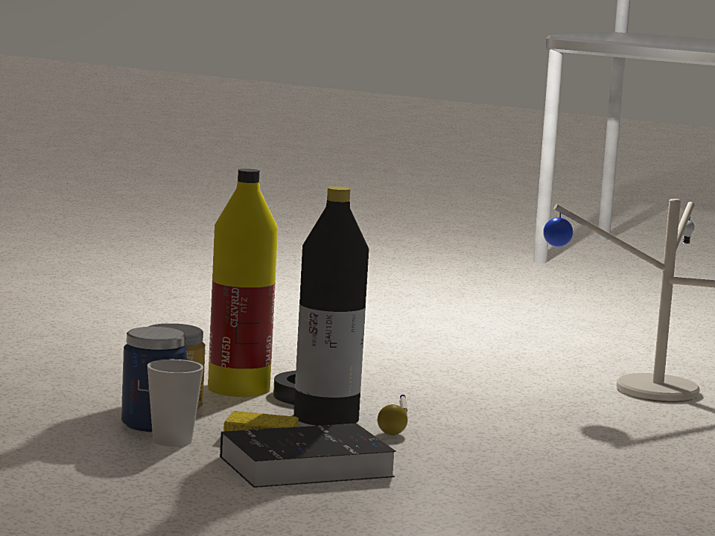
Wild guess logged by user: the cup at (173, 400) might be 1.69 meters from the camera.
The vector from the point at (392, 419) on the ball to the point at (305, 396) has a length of 0.13 meters.
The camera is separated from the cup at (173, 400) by 2.17 meters.
